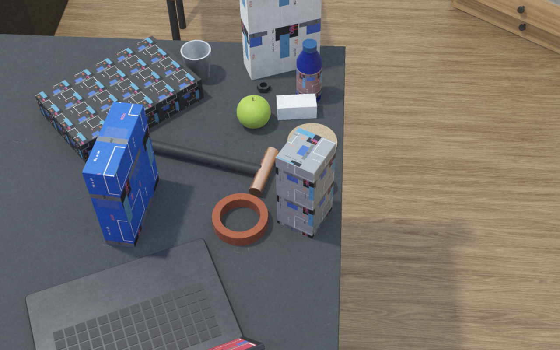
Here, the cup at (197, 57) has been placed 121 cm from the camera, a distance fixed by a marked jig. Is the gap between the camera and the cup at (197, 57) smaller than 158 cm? yes
